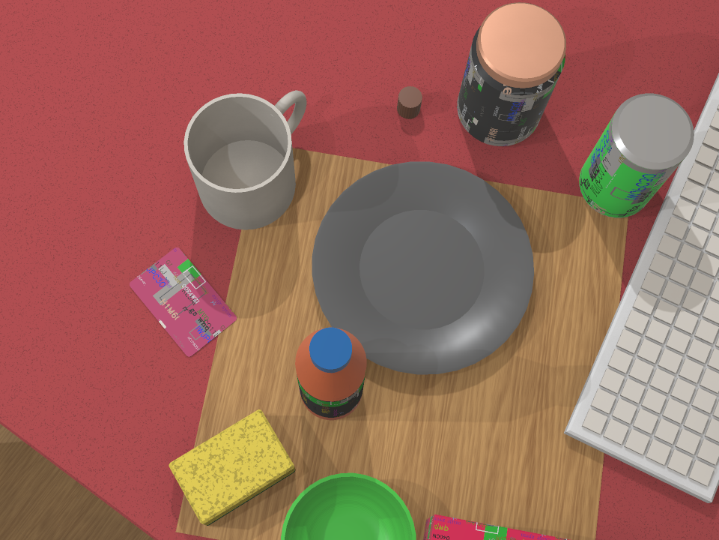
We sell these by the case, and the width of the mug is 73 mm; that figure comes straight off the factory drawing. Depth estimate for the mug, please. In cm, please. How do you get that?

True size = 7.3 cm (given)
Opposite edges: (186, 160), (293, 160)
Apparent size = 293 - 186 = 107 px
Focal length: about 1020 px
Distance = focal length * true size / apparent size = 1020 * 7.3 / 107 = 69.6 cm
